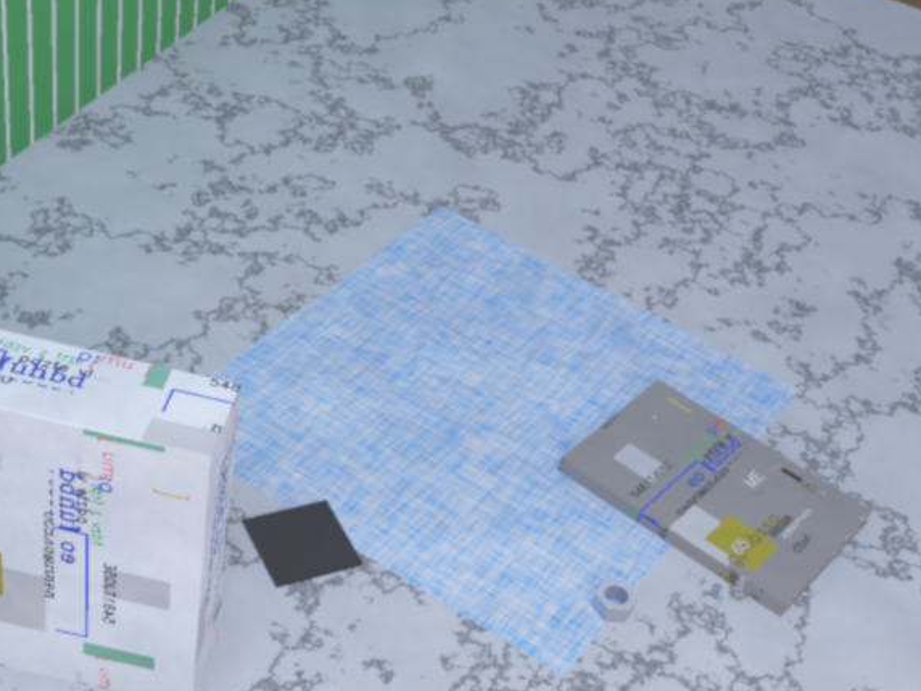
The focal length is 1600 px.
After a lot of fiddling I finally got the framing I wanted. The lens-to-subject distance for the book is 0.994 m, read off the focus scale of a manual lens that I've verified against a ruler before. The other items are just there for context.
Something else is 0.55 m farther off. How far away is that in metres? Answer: 1.544 m
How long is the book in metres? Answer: 0.165 m
